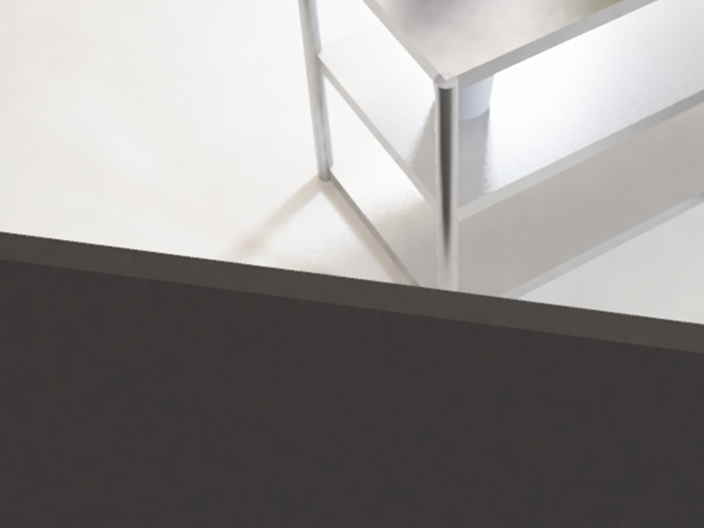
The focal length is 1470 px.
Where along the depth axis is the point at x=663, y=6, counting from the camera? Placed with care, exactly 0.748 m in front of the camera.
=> 0.748 m
